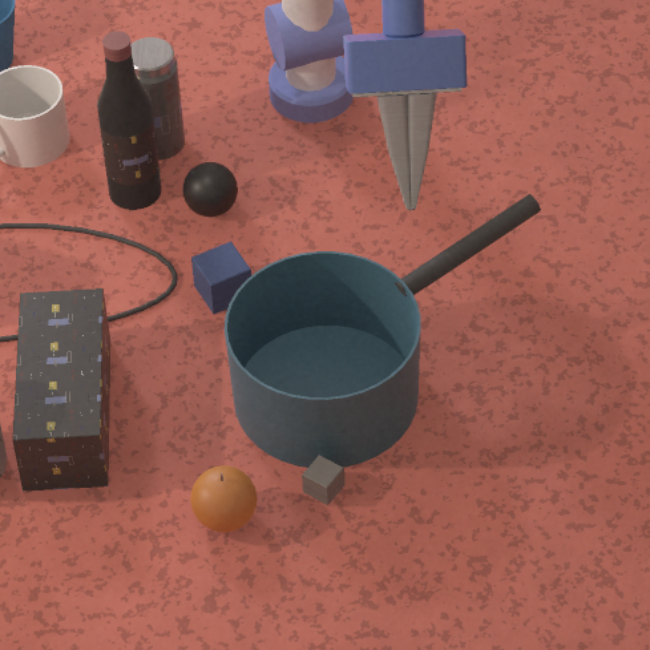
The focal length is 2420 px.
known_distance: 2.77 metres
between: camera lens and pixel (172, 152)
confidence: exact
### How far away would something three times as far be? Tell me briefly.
That would be 8.31 metres.

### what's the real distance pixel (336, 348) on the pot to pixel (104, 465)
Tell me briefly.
Straight line: 0.29 metres.

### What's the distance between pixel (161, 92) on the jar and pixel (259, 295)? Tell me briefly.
I get 0.31 metres.

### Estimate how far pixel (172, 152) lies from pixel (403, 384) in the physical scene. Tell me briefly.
0.49 metres

